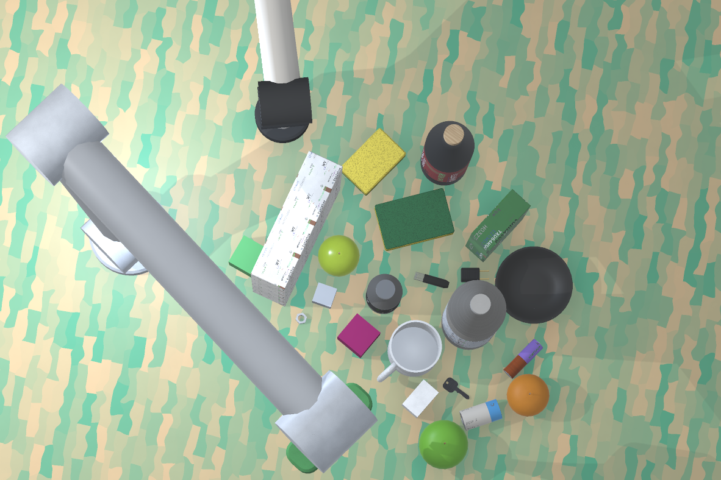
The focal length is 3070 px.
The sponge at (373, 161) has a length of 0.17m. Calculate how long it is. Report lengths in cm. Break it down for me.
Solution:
Actual span = 17.0 cm, as given
There's nothing to calculate: the length is 17.0 cm.
